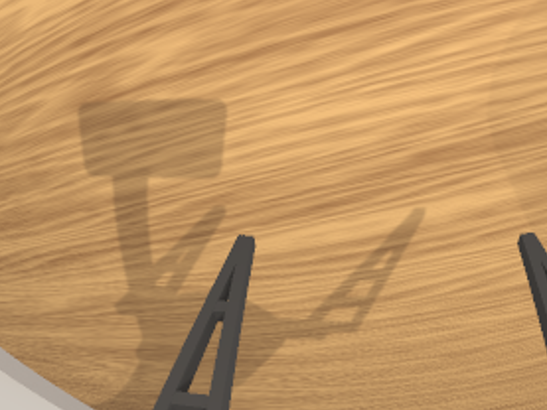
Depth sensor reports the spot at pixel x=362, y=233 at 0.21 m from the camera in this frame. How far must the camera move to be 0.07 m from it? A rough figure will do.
It works out to 0.14 m.
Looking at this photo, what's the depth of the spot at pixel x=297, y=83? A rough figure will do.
It's 0.16 m away.
